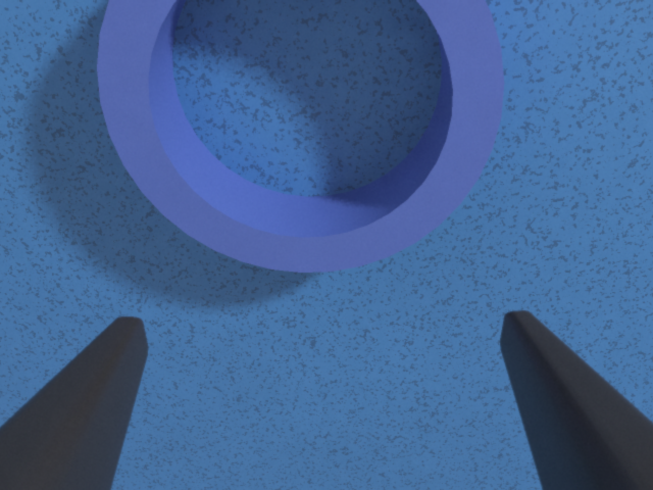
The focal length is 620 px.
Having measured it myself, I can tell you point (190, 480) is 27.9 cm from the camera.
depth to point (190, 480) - 27.9 cm
